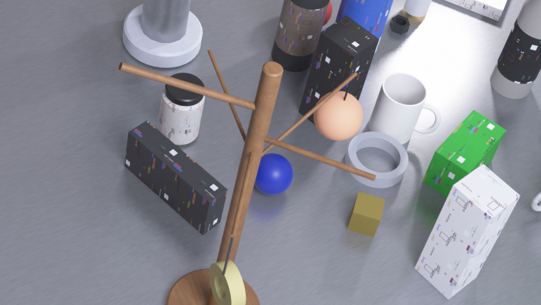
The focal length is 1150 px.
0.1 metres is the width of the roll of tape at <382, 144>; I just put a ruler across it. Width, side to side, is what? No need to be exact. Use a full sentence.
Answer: Width-wise, the roll of tape at <382, 144> comes in at 0.1 metres.
